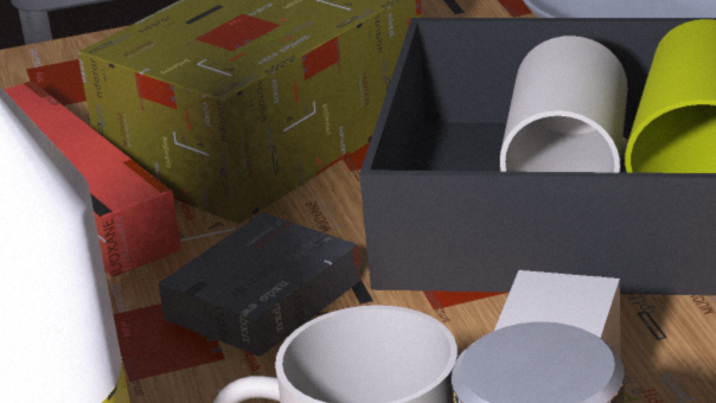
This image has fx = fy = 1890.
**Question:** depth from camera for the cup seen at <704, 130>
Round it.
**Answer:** 1.09 m.

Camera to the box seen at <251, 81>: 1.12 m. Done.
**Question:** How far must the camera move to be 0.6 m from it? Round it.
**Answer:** 0.52 m.

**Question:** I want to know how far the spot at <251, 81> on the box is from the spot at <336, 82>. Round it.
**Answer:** 0.08 m.

